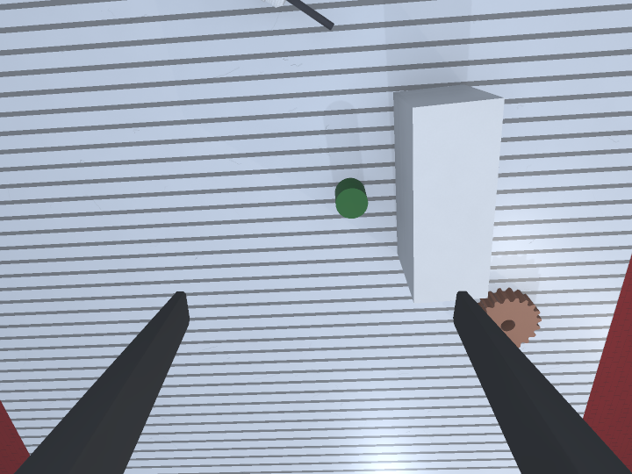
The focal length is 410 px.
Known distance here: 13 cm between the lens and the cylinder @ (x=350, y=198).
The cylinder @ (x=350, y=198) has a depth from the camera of 13 cm.
